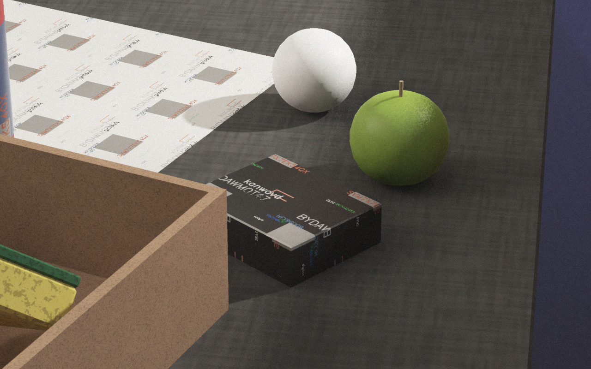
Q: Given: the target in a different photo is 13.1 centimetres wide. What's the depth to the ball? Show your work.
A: Physical span ≈ 5.6 cm
Opposite edges: (284, 40), (343, 99)
Span in pixels = √((343 − 284)² + (99 − 40)²) = 83 px
Focal length ≈ 1770 px
Depth = focal length × physical span ÷ span in pixels = 1770 × 5.6 ÷ 83 = 119.4 cm
